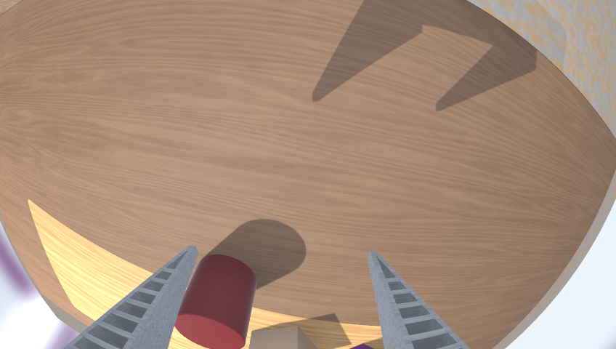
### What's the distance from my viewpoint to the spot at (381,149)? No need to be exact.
0.17 metres

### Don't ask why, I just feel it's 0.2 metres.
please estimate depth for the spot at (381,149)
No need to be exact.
0.17 metres

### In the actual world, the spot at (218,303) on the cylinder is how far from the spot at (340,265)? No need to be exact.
0.11 metres

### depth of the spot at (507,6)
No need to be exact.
0.76 metres

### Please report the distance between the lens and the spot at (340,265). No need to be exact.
0.21 metres

